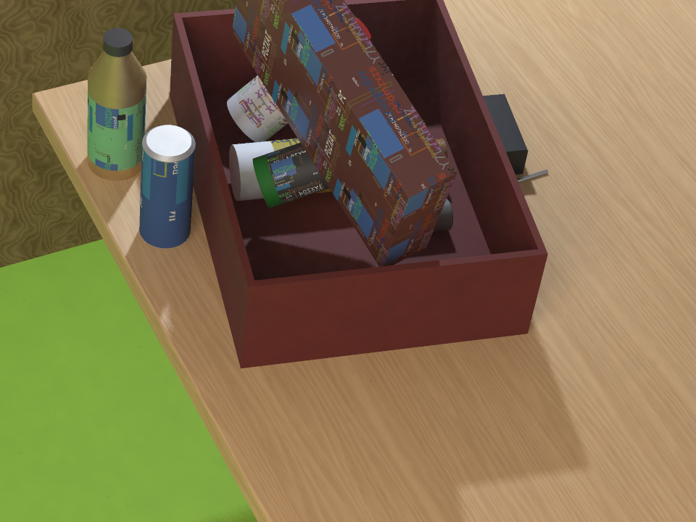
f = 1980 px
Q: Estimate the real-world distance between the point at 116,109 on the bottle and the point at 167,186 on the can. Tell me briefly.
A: roughly 0.11 m
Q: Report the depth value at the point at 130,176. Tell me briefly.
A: About 2.12 m.
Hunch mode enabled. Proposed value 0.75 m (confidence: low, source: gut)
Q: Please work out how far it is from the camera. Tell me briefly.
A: It's about 2.12 m away.
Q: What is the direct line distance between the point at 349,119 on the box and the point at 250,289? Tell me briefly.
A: Close to 0.19 m.
